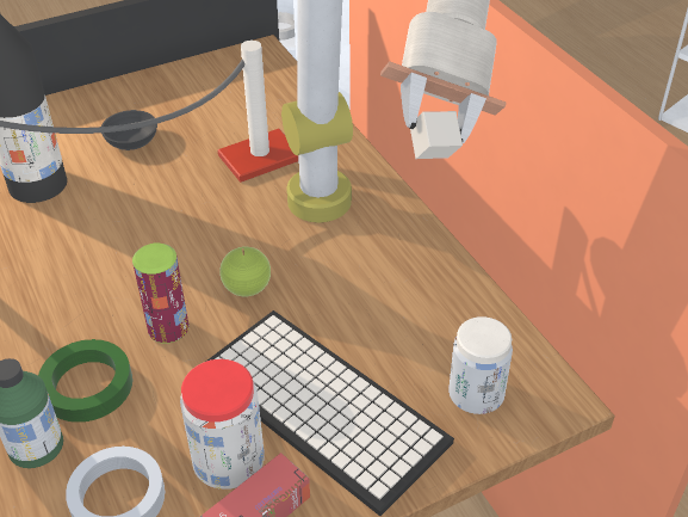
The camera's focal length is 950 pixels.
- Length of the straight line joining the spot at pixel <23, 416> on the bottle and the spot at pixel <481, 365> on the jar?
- 19.9 inches
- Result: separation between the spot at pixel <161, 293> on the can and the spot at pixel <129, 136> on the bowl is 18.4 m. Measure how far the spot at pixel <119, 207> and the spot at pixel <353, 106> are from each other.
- 27.9 inches
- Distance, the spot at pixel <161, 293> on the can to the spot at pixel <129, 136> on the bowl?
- About 18.4 inches, going by the photo. Is 18.4 m a typo?
